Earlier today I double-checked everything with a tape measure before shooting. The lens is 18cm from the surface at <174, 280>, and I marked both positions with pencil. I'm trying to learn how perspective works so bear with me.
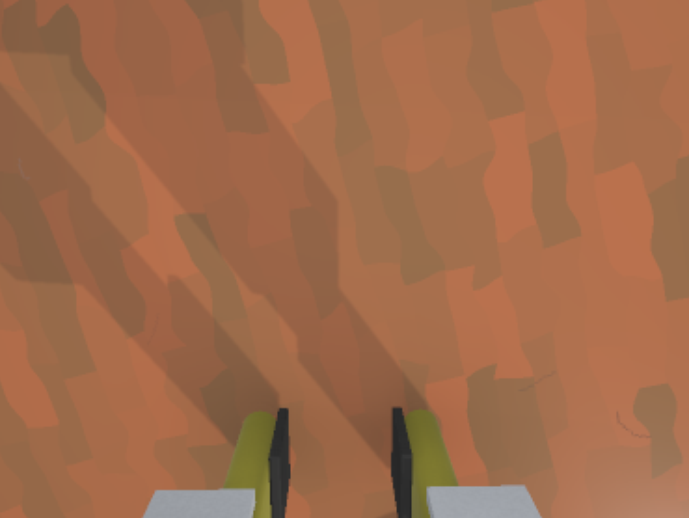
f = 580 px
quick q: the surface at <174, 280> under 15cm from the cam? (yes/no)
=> no
